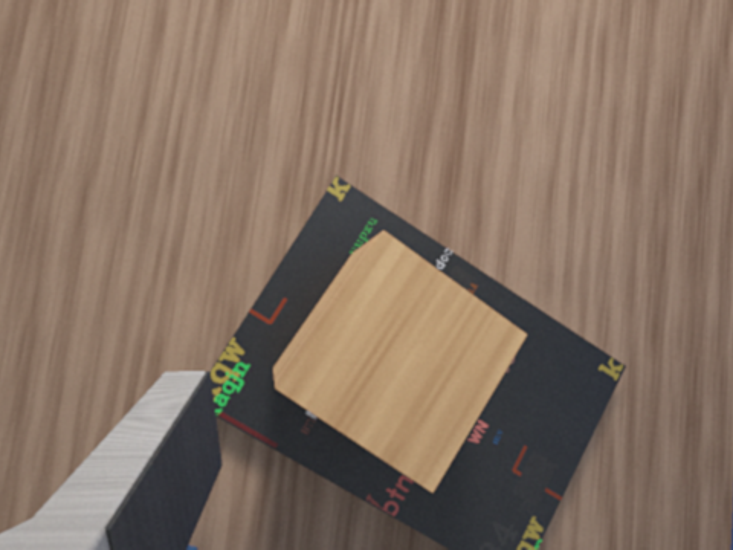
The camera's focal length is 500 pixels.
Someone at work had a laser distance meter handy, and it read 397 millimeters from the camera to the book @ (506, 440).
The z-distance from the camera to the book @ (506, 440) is 397 millimeters.
